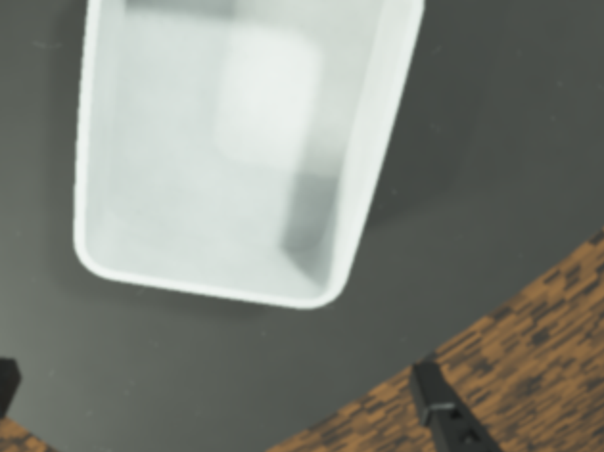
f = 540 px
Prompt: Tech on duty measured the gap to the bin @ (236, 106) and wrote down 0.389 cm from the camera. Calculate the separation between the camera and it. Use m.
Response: About 0.389 m, going by the photo. Is 0.389 cm a typo?

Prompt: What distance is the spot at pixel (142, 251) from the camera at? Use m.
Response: 0.396 m

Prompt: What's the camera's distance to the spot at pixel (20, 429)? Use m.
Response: 1.406 m

